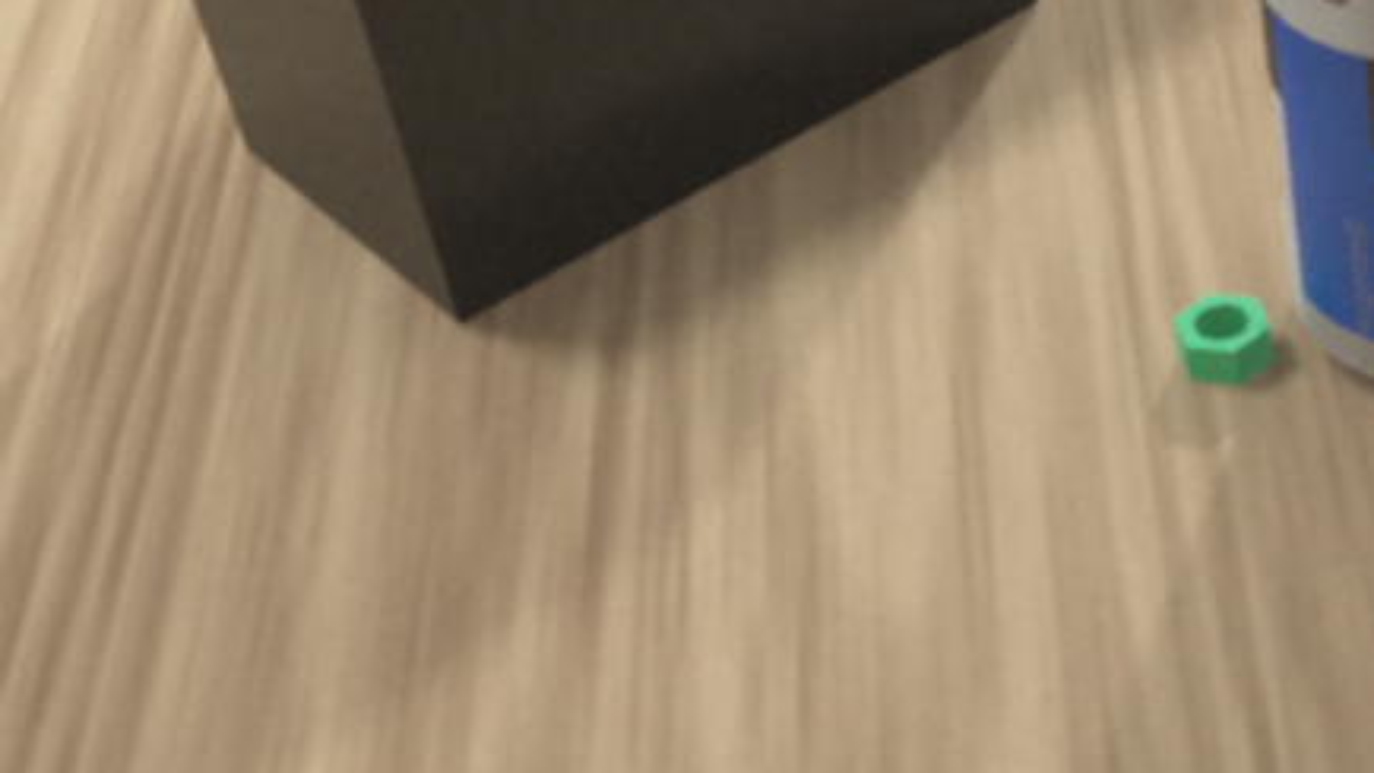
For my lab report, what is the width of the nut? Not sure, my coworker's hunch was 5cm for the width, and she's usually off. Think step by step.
Distance from the camera ≈ 58.0 cm
Edge pixels: (1179, 340), (1271, 340)
Apparent size = 1271 - 1179 = 92 px
Focal length ≈ 3160 px
Physical size = distance from the camera · apparent size / focal length = 58.0 · 92 / 3160 = 1.7 cm
